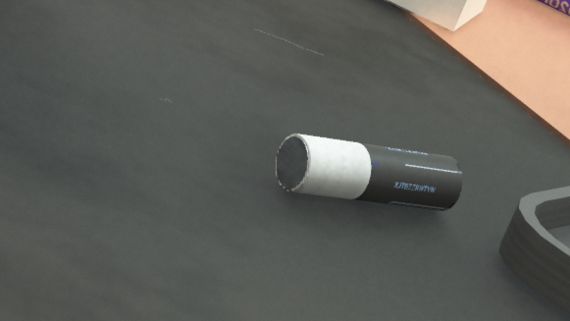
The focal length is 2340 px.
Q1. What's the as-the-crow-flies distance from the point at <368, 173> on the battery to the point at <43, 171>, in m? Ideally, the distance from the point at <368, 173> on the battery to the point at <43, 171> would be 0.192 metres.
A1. 0.091

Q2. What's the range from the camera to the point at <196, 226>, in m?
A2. 0.532

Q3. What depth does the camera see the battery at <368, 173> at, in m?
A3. 0.578

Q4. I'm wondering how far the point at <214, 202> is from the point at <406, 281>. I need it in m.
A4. 0.049

